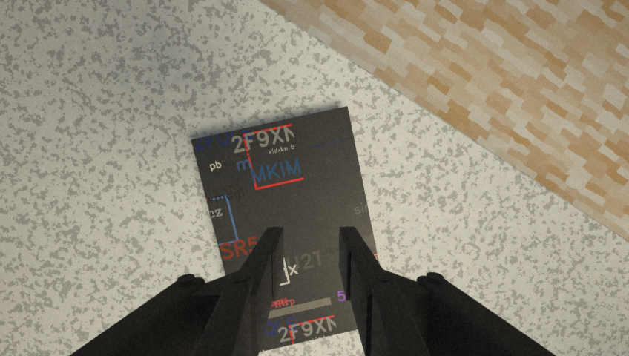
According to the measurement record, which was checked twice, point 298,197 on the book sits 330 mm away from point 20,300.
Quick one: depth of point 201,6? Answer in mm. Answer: approx. 267 mm
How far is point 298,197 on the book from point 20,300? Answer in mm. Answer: 330 mm
